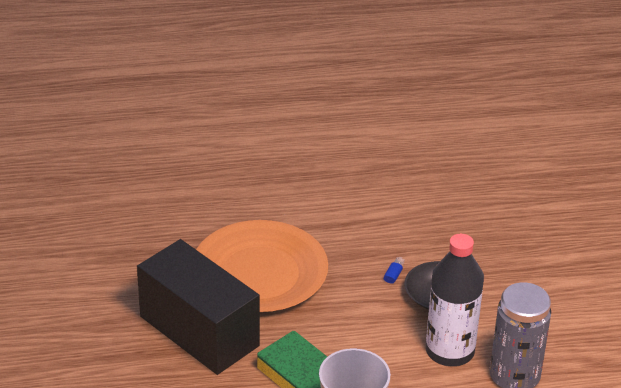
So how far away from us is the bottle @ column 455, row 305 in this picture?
2.03 meters
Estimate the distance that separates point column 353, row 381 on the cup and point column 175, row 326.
0.27 meters
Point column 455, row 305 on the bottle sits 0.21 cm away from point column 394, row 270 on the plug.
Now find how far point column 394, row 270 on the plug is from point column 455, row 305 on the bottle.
Roughly 0.21 meters. The 0.21 cm figure must have the wrong number or unit.
